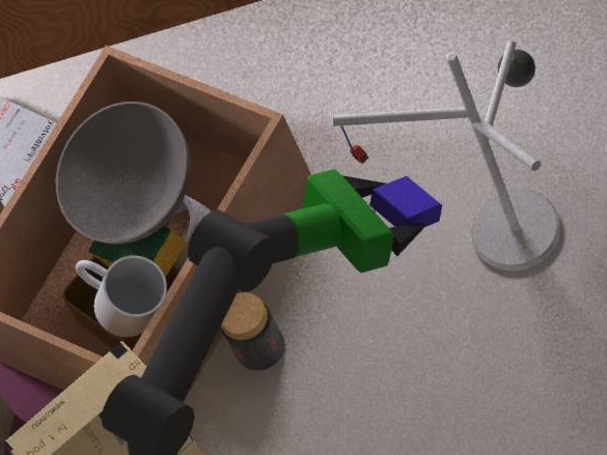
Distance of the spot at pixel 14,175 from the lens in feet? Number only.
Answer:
14
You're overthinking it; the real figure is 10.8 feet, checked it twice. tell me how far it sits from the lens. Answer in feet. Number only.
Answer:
10.8
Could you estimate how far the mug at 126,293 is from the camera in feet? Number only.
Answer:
10.2
